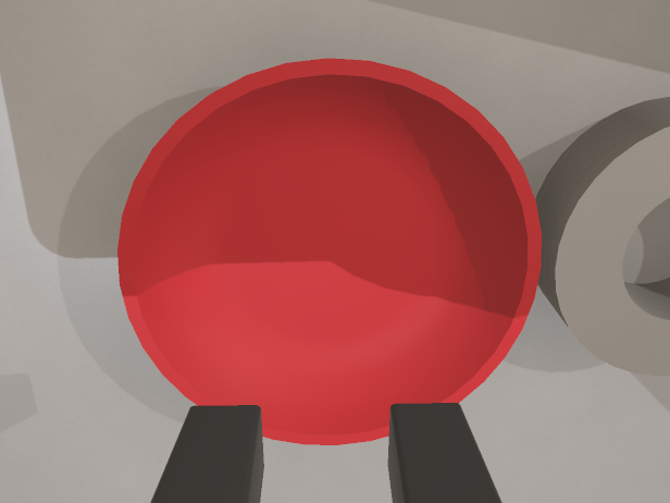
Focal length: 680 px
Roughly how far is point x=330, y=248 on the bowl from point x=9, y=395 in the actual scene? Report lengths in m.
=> Straight line: 0.091 metres.
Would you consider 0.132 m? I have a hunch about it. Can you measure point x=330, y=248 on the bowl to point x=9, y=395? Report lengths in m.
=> About 0.091 metres.
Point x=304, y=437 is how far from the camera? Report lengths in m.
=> Point x=304, y=437 sits about 0.163 metres away.
